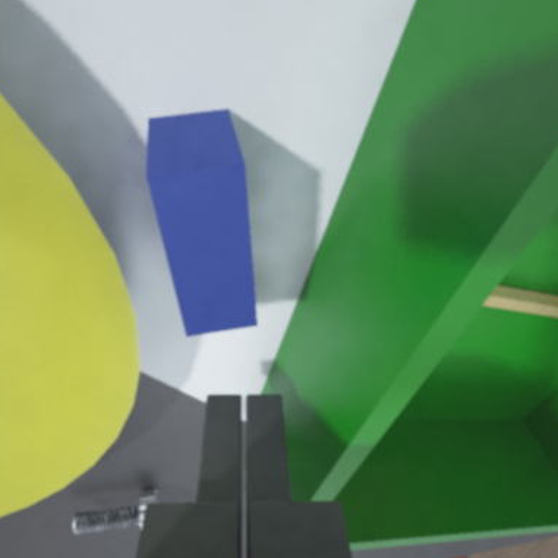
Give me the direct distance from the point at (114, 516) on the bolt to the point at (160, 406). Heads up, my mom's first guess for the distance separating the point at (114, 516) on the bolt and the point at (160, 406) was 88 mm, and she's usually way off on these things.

I get 76 mm.

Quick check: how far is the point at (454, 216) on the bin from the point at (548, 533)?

The distance is about 466 mm.

